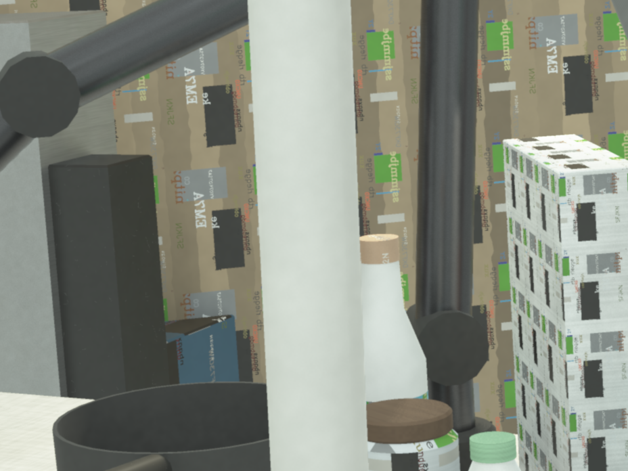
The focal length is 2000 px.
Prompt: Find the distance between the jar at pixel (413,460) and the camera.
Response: Looks like 4.4 feet.

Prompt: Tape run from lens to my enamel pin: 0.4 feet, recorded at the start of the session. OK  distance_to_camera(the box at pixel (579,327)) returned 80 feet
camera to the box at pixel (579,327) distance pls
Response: That 80 feet doesn't fit this picture. I'd estimate 4.5 feet.

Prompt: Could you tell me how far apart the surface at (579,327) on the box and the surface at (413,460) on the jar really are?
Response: Straight line: 0.5 feet.

